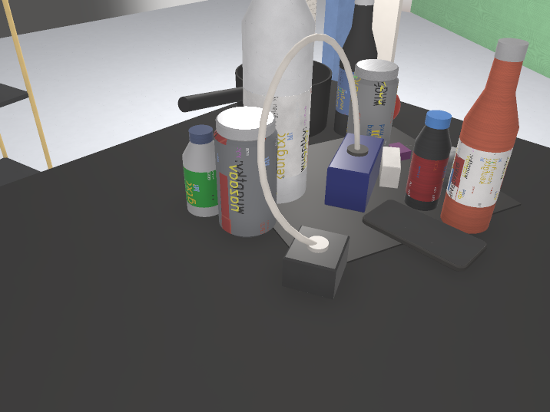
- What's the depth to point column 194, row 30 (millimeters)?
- Around 4647 millimeters.
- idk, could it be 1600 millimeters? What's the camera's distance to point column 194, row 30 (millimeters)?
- Around 4647 millimeters.
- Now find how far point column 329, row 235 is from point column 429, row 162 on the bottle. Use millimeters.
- Around 179 millimeters.
